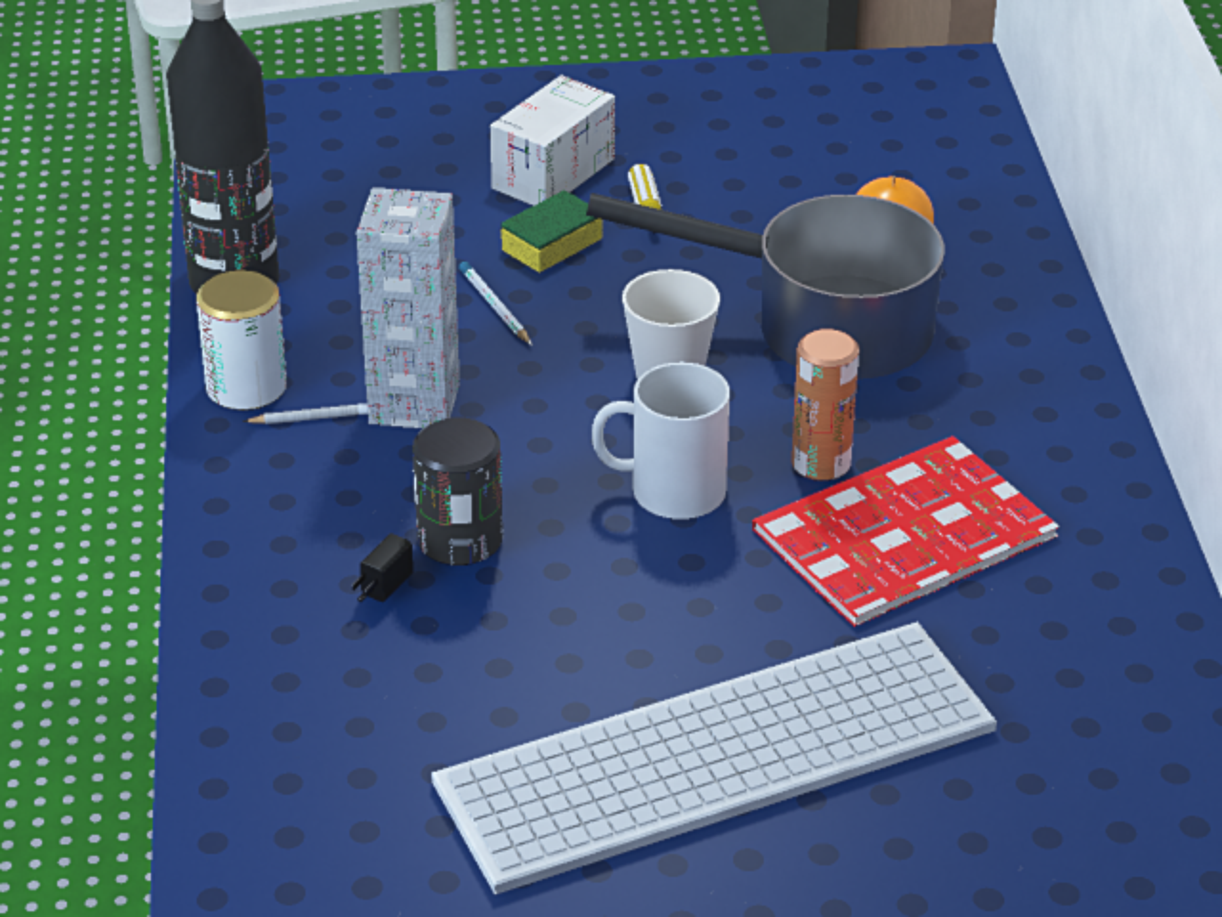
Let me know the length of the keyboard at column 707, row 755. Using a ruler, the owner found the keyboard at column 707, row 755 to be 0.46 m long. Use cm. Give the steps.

Real size ≈ 46.0 cm (from the question)
So the length is 46.0 cm.
